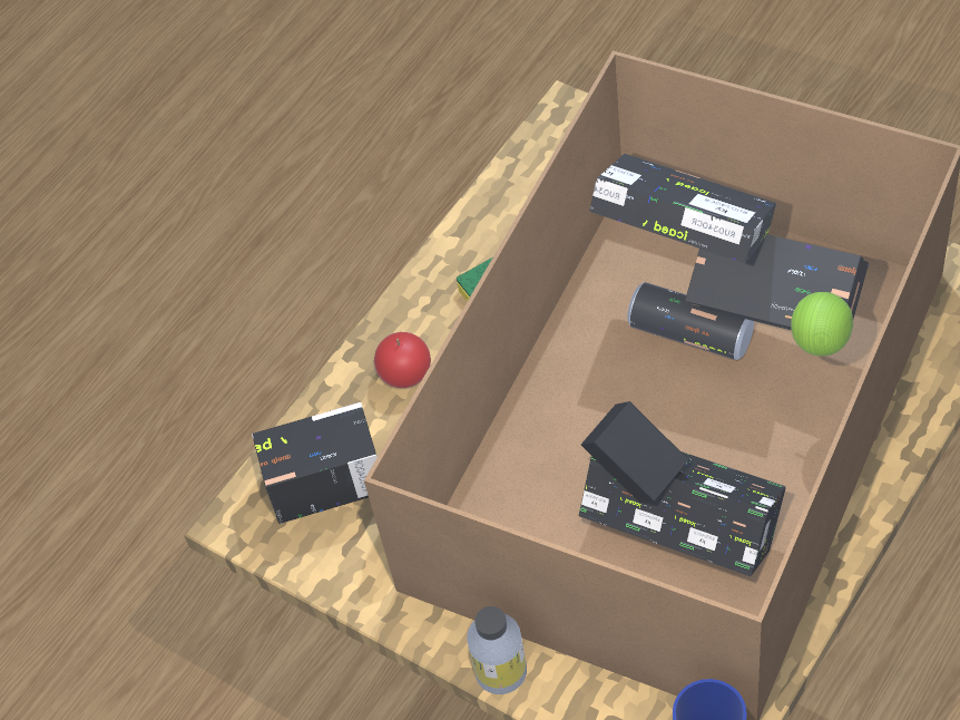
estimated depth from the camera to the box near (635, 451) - 1.9 m
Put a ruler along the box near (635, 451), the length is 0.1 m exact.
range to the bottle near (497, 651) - 1.9 m
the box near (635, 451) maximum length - 0.1 m
